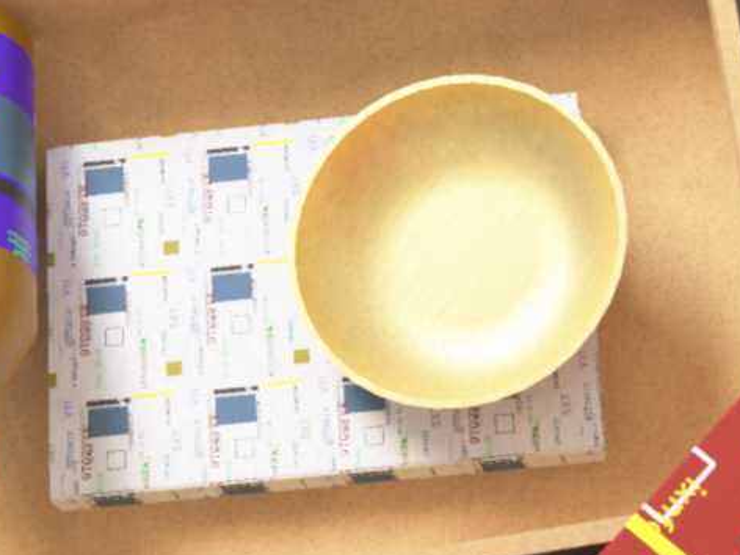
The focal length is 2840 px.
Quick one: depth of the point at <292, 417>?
46.7 in
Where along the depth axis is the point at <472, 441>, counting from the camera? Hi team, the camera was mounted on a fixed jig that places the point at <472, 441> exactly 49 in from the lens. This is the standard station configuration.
49 in
